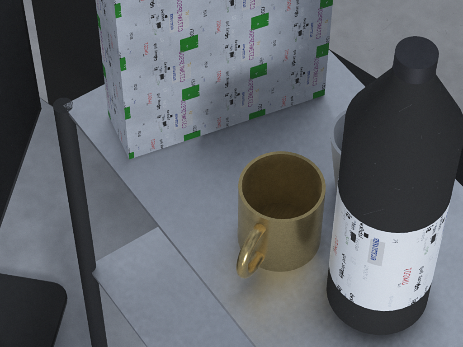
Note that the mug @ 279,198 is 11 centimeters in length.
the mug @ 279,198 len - 11 centimeters.
